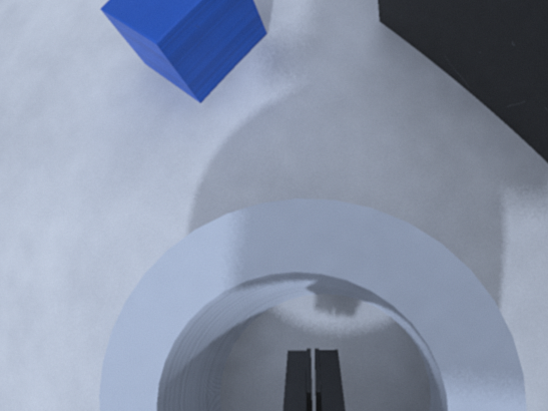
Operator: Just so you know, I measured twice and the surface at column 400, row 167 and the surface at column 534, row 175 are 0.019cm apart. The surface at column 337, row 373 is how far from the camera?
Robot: 10.7cm
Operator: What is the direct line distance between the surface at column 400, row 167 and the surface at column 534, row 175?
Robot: Roughly 5.4cm. The 0.019cm figure must have the wrong number or unit.
